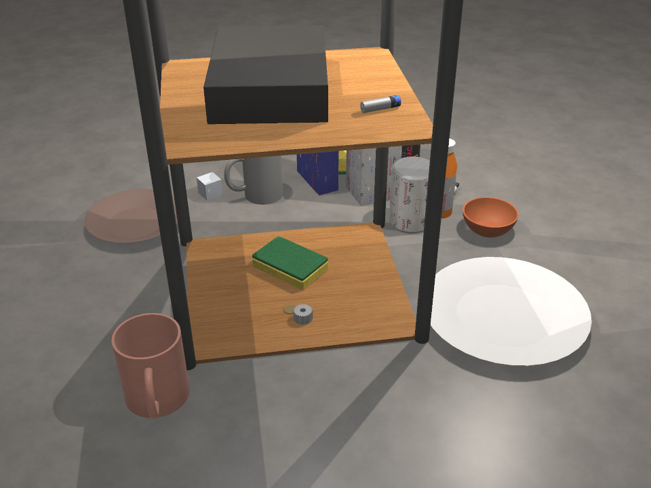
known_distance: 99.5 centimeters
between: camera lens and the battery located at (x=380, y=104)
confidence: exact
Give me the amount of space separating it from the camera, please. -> 99.5 centimeters.
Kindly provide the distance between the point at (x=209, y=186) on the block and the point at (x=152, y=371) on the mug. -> Straight line: 54.2 centimeters.
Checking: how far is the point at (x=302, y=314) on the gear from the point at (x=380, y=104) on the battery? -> It comes to 34.3 centimeters.
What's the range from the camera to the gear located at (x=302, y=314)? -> The depth is 114.9 centimeters.
